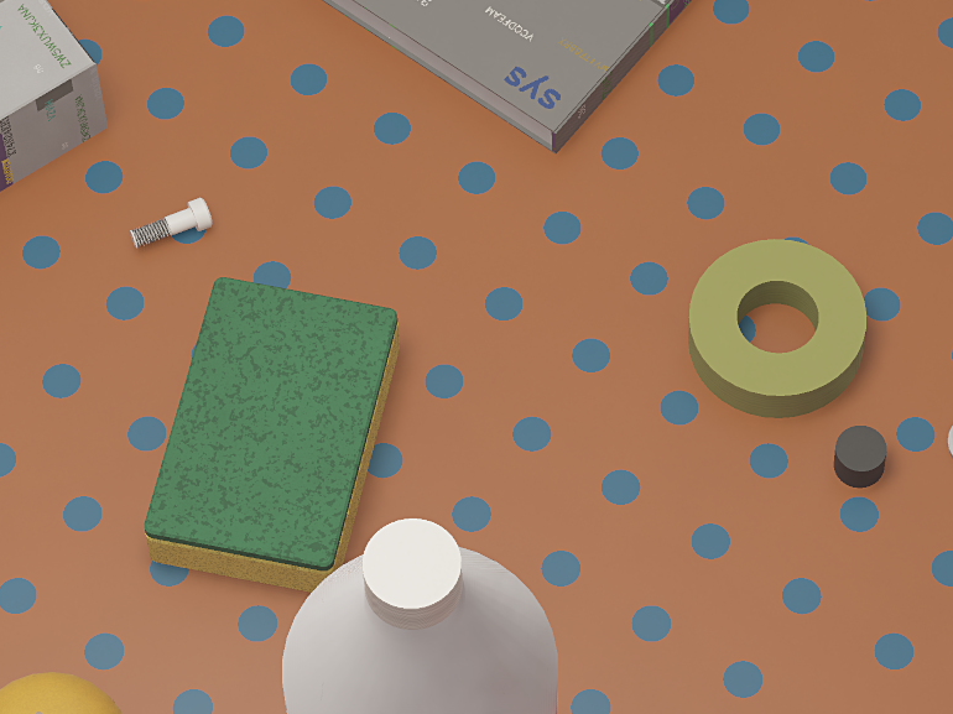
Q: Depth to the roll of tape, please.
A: Relative to the camera, the roll of tape sits at a depth of 1.71 meters.
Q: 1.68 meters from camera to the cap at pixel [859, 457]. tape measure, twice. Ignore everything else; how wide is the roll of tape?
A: In reality, the roll of tape is 0.07 meters wide.
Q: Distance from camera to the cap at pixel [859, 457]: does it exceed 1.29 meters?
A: yes
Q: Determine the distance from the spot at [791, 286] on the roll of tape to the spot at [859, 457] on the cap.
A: Measured point to point, the spot at [791, 286] on the roll of tape and the spot at [859, 457] on the cap are 0.08 meters apart.
